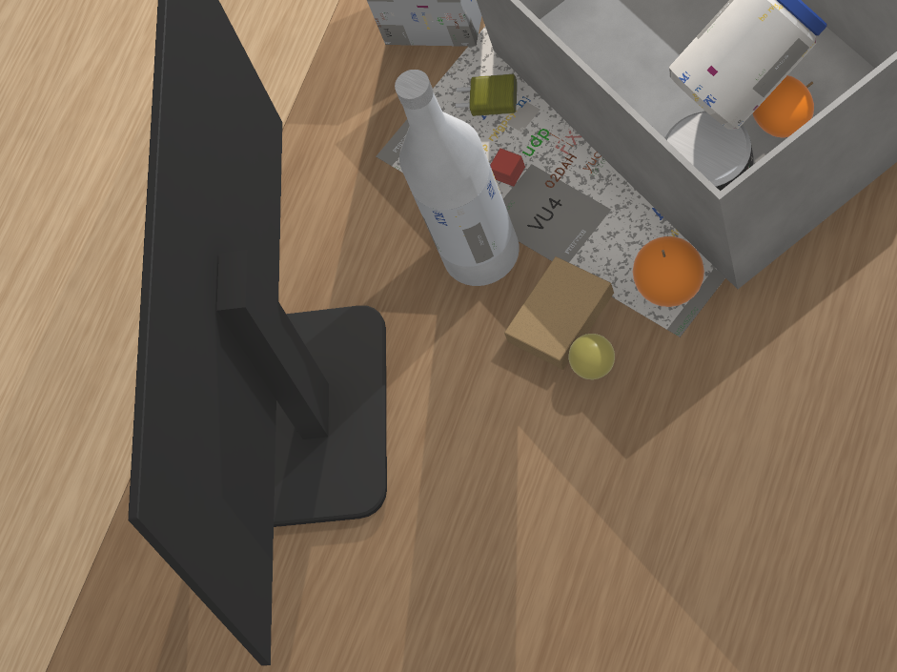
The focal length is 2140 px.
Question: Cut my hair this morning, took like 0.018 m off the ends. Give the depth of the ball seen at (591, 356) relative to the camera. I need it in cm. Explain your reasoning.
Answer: Real span: about 4.2 cm
Endpoints: (568, 356), (614, 356)
Apparent span = 614 - 568 = 46 px
Distance = focal length * real span / apparent span = 2140 * 4.2 / 46 = 195.4 cm
